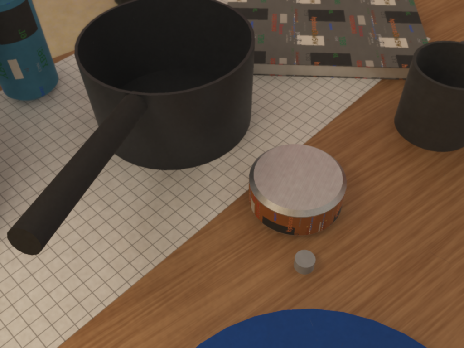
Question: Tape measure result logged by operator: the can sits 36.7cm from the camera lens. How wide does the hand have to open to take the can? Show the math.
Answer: Distance ≈ 36.7 cm, as given
Edge pixels: (248, 190), (345, 190)
Size in pixels = 345 - 248 = 97 px
Focal length ≈ 480 px
True size = distance × size in pixels / focal length = 36.7 × 97 / 480 = 7.4 cm
